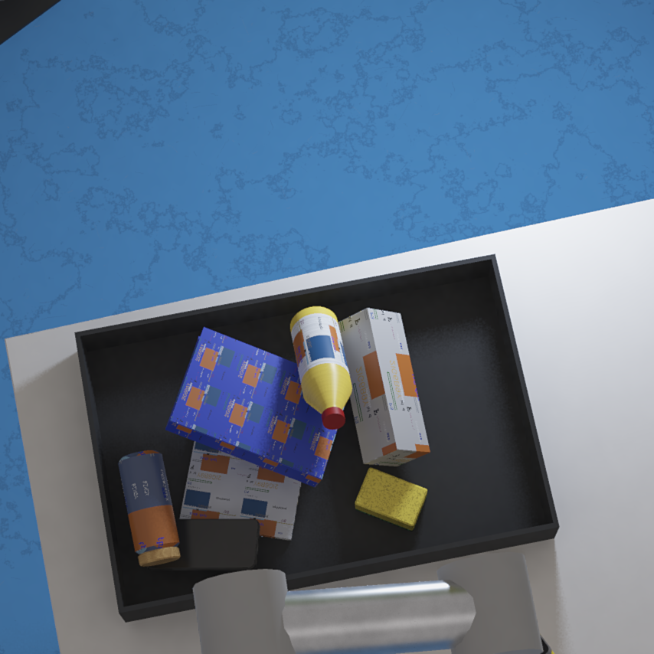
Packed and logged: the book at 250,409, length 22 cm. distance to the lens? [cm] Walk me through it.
Physical size: about 22.0 cm (your figure)
Opposite edges: (184, 378), (335, 436)
Apparent size = sqrt((335 - 184)^2 + (436 - 378)^2) = 162 px
Focal length: about 1890 px
Distance from the camera = focal length * physical size / apparent size = 1890 * 22.0 / 162 = 256.7 cm
